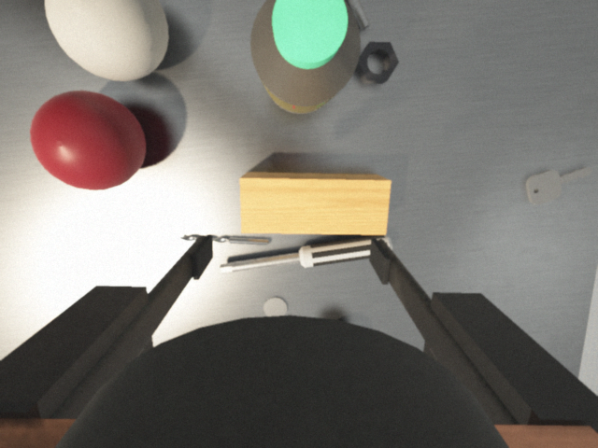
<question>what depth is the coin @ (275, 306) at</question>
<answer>The depth of the coin @ (275, 306) is 298 mm.</answer>
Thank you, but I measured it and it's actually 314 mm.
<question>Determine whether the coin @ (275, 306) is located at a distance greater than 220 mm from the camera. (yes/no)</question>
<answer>yes</answer>
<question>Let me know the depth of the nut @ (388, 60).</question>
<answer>The range from the camera to the nut @ (388, 60) is 251 mm.</answer>
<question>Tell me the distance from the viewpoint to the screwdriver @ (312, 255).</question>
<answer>The depth at the screwdriver @ (312, 255) is 282 mm.</answer>
